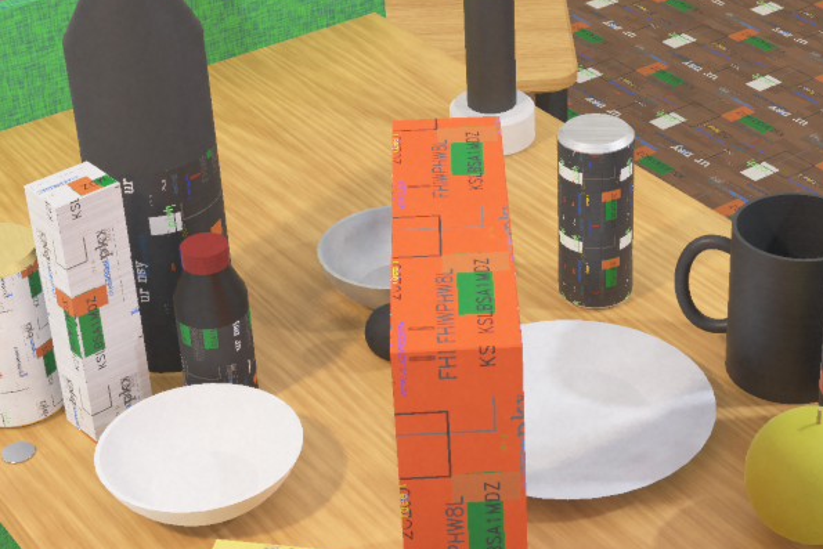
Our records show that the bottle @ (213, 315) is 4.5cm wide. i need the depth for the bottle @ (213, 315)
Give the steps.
Real size ≈ 4.5 cm (given)
Edge pixels: (176, 316), (247, 308)
Size in the image = √((247 - 176)² + (316 - 308)²) = 71 px
Focal length ≈ 1810 px
Distance from the camera = focal length × real size / size in the image = 1810 × 4.5 / 71 = 114.7 cm
